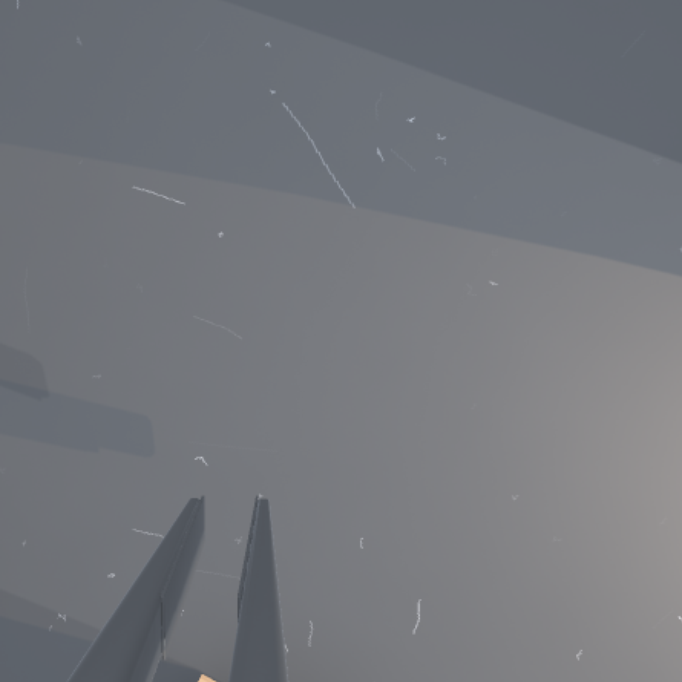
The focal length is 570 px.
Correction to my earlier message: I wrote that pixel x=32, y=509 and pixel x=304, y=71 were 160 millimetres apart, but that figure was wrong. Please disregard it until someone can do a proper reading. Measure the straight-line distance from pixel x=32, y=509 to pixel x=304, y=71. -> About 166 millimetres apart.
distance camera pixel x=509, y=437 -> It's 170 millimetres away.
